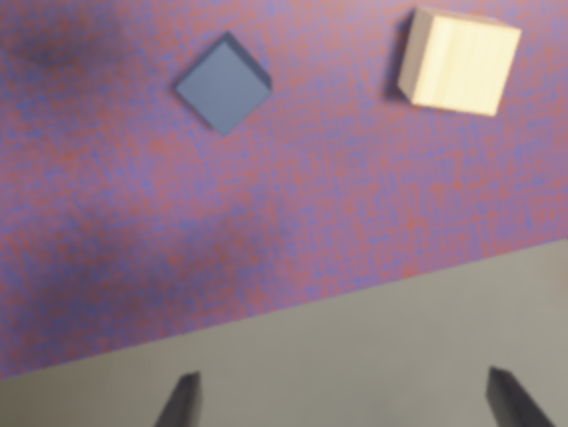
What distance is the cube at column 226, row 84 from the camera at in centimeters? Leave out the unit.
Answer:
26.7
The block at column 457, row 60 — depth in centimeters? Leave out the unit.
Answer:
25.9
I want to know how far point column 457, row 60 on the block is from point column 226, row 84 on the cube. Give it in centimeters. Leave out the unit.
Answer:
9.5
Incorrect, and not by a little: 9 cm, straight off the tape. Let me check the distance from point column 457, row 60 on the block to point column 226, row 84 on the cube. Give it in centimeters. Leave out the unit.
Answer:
9
